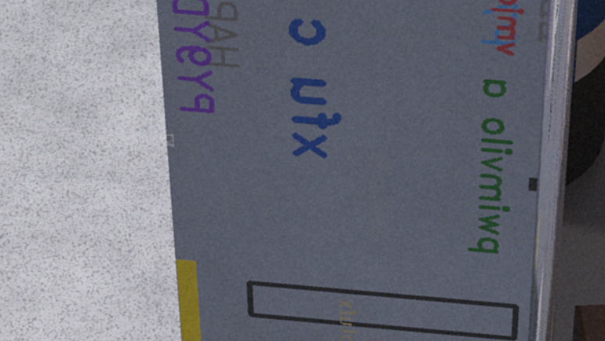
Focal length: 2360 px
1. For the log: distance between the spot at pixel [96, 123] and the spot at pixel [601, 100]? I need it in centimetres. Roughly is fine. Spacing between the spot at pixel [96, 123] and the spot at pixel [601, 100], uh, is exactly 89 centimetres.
89 centimetres
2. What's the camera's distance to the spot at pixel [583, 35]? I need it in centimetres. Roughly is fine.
50 centimetres
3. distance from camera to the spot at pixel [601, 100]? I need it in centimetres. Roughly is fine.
53 centimetres
